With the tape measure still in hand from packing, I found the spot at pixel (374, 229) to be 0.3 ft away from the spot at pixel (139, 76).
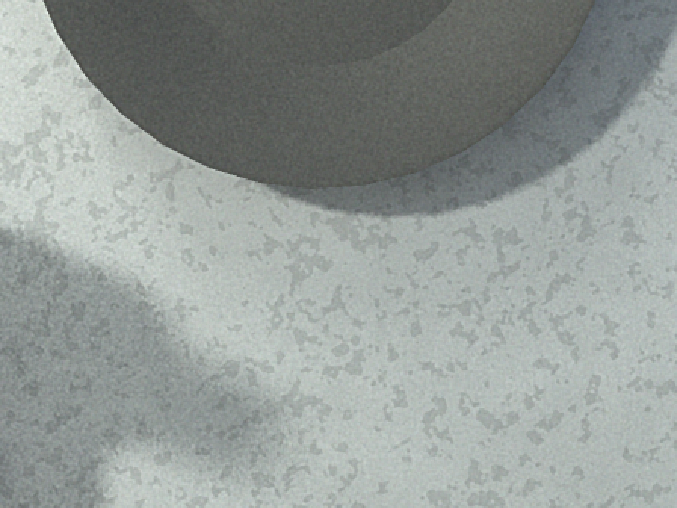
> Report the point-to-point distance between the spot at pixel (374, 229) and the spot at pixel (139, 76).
That's given as 0.3 ft.
